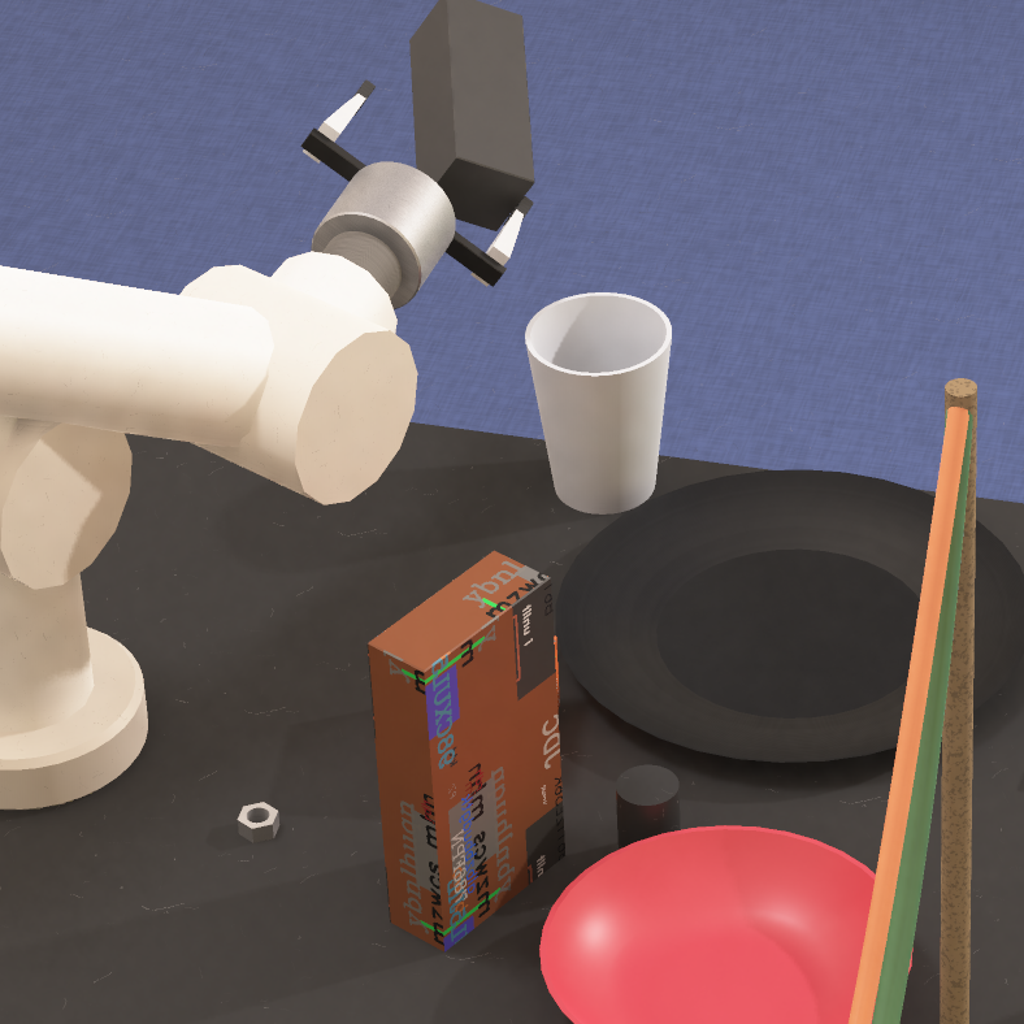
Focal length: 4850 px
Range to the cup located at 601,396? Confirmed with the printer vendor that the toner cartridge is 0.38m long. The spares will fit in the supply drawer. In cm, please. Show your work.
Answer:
Real size ≈ 7.0 cm
Edge pixels: (538, 403), (663, 403)
Apparent size = 663 - 538 = 125 px
Depth = focal length × real size / apparent size = 4850 × 7.0 / 125 = 271.6 cm
